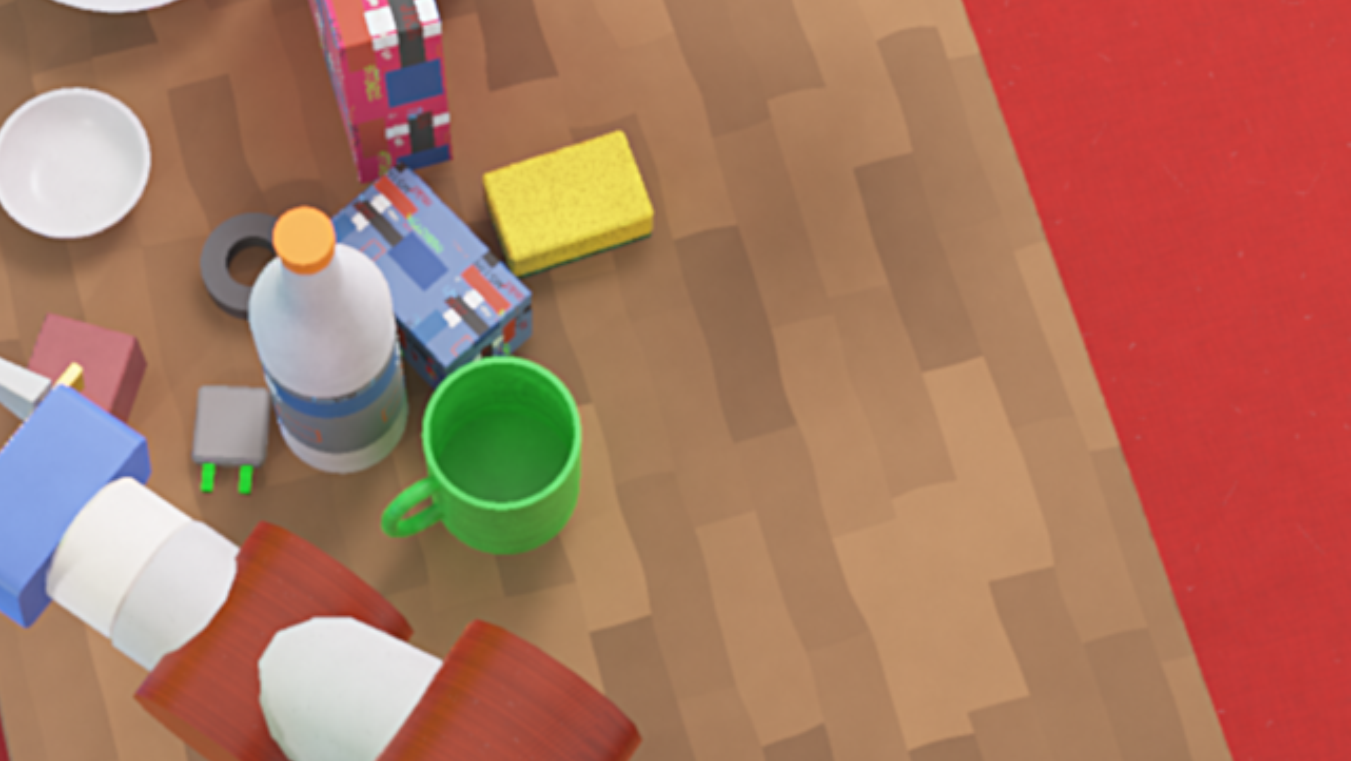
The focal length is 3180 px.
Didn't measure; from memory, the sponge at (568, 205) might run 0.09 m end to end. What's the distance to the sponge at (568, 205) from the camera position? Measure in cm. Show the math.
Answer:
Physical size ≈ 9.0 cm
Edges: (496, 228), (640, 181)
Apparent size = √((640 - 496)² + (228 - 181)²) = 151 px
Distance from the camera = focal length × physical size / apparent size = 3180 × 9.0 / 151 = 189.5 cm
